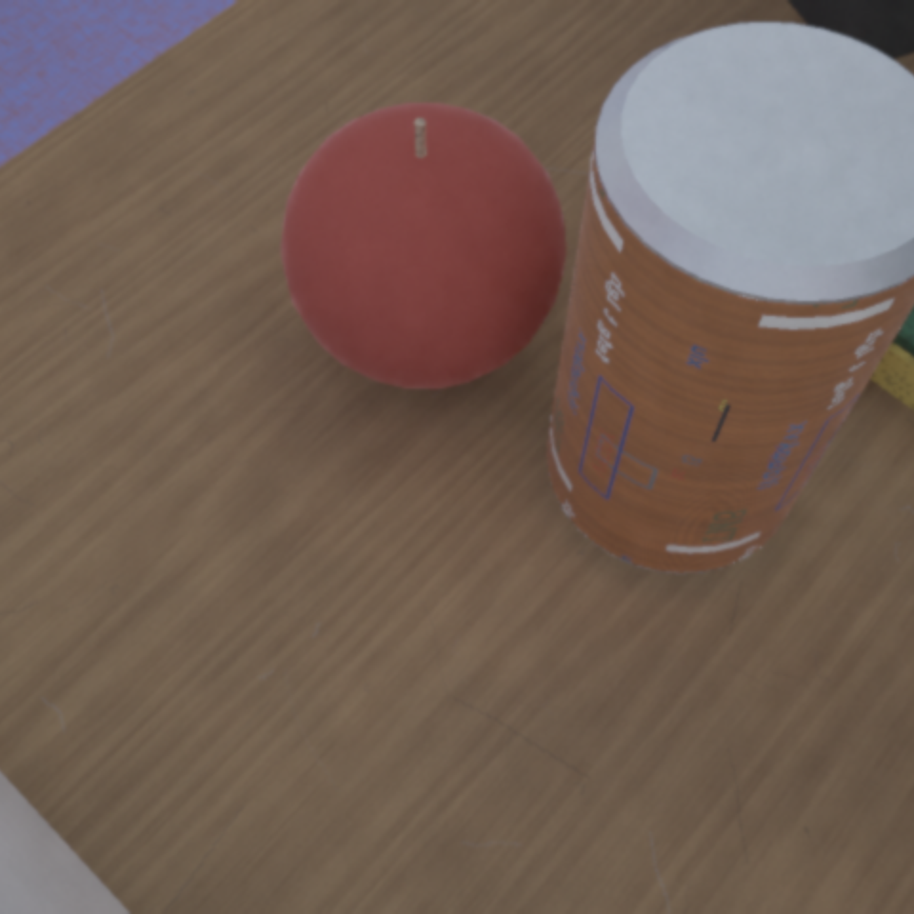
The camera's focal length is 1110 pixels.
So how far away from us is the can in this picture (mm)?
184 mm.
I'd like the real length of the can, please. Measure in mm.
129 mm.
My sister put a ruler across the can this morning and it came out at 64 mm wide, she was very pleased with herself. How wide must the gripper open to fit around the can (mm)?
64 mm.
